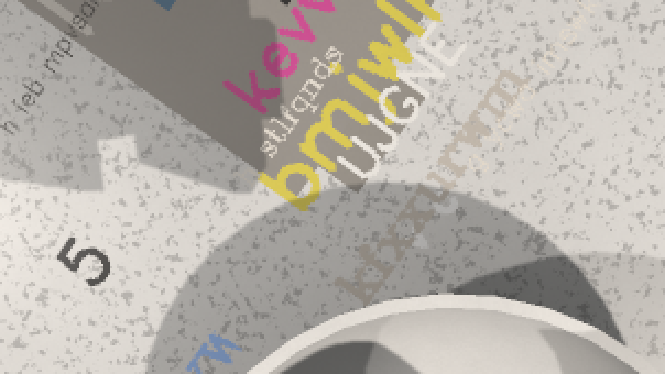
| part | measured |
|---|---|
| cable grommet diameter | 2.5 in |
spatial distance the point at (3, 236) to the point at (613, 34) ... 6.6 in
